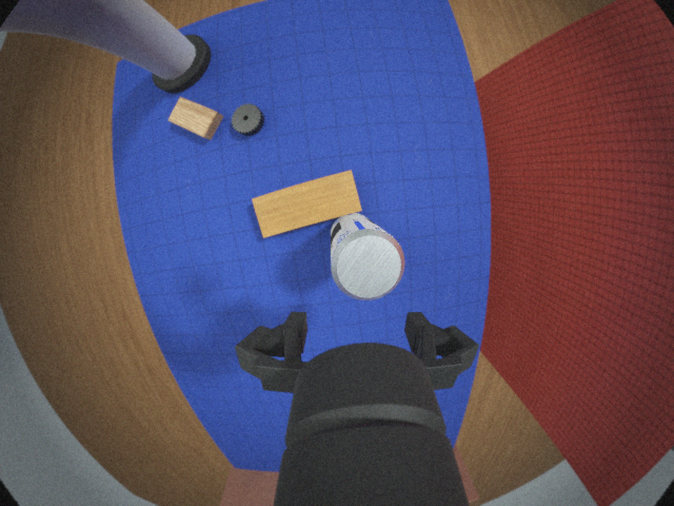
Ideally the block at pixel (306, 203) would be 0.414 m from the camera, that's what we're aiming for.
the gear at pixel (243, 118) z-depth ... 0.248 m
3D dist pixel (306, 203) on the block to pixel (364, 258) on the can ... 0.118 m
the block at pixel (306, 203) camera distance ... 0.262 m
